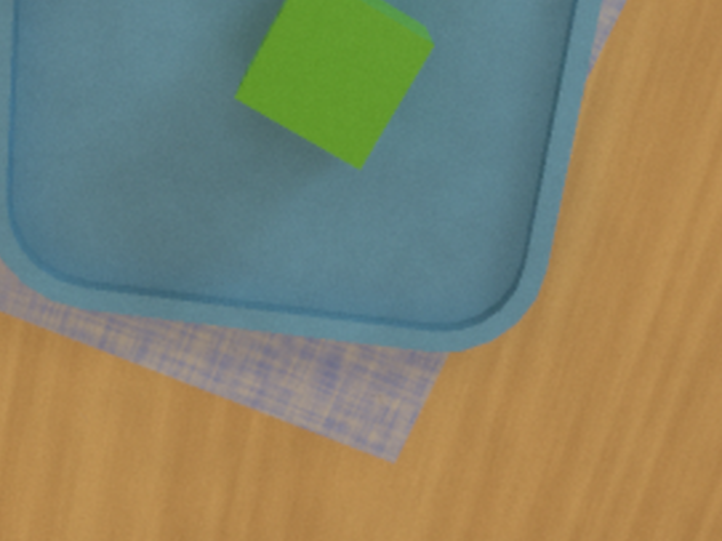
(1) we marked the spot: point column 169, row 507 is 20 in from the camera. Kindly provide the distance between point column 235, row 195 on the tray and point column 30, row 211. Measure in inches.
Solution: ~3 in
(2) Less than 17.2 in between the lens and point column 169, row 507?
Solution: no
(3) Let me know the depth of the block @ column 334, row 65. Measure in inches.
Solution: ~15.8 in
